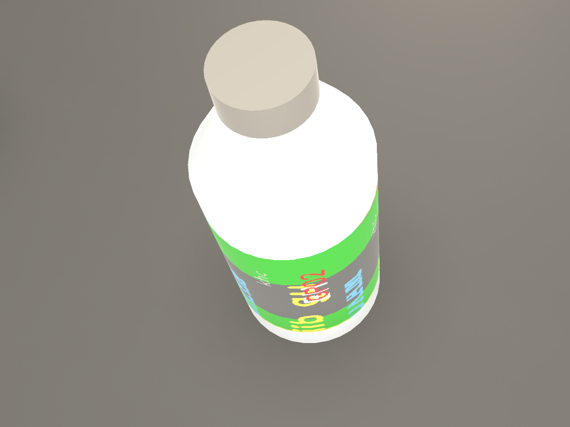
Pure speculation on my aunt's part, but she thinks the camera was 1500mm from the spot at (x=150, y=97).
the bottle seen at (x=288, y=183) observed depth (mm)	206
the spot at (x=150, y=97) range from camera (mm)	379
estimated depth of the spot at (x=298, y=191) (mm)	208
